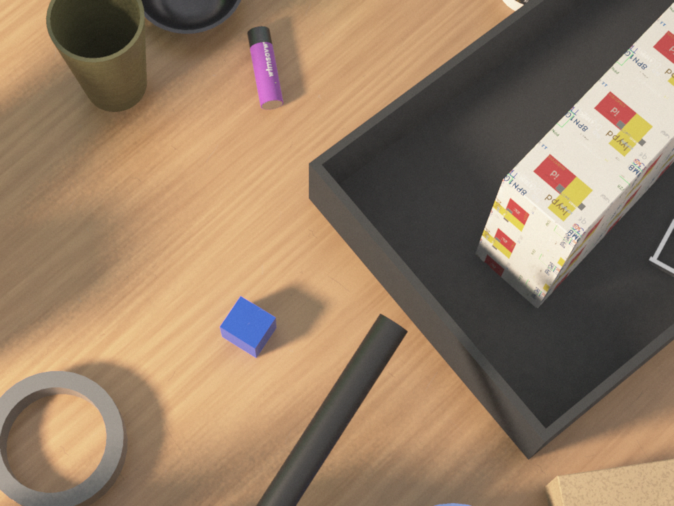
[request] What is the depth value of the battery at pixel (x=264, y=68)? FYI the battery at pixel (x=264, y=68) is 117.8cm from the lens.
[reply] 117.8cm
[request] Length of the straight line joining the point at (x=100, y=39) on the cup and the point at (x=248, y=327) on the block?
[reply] 27.9cm
